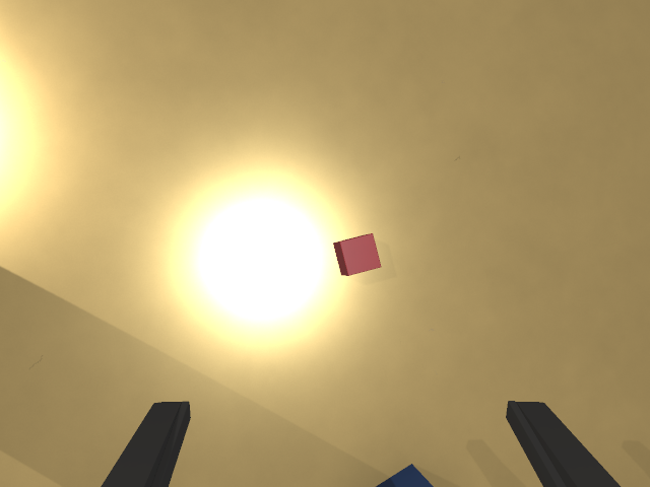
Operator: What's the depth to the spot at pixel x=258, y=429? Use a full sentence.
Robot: The spot at pixel x=258, y=429 has a depth from the camera of 37.6 centimetres.
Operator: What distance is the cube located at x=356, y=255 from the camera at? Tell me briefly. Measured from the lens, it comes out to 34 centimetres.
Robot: The depth of the cube located at x=356, y=255 is 34 centimetres.
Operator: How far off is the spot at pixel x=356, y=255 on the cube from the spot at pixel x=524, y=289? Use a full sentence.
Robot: Measured point to point, the spot at pixel x=356, y=255 on the cube and the spot at pixel x=524, y=289 are 12.4 centimetres apart.
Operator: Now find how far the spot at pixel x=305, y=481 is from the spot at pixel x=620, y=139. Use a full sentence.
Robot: The Euclidean distance from the spot at pixel x=620, y=139 to the spot at pixel x=305, y=481 measures 31.4 centimetres.
